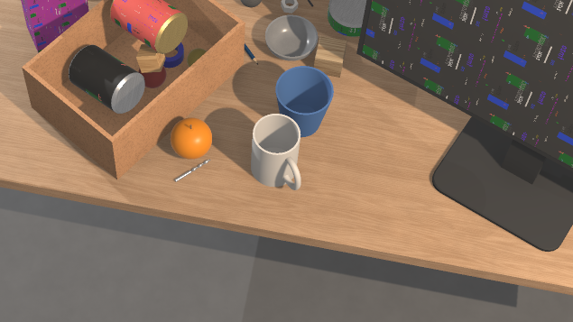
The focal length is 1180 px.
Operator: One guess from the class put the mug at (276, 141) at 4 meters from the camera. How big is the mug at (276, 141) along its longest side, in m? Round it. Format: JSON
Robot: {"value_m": 0.1}
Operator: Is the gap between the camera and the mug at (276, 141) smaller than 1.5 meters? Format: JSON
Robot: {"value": false}
